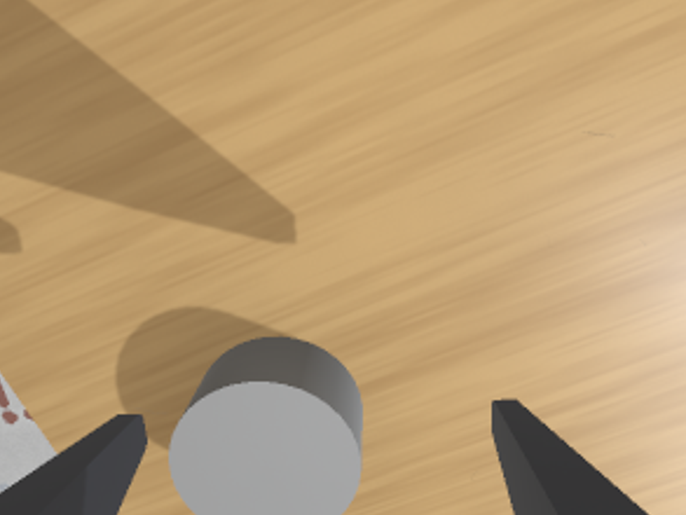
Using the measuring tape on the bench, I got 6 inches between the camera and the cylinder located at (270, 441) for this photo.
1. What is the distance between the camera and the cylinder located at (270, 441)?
6 inches
